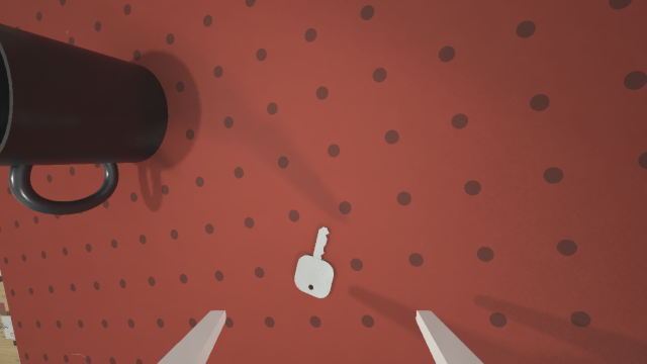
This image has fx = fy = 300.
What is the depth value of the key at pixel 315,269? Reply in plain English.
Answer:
It's about 0.214 metres away.
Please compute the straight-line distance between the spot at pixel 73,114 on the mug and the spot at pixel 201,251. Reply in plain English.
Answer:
The distance is about 0.131 metres.
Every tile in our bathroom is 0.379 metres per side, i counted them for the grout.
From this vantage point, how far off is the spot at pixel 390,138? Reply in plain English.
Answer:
Estimated at 0.191 metres.
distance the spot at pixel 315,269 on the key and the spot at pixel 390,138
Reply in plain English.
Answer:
0.104 metres or so.
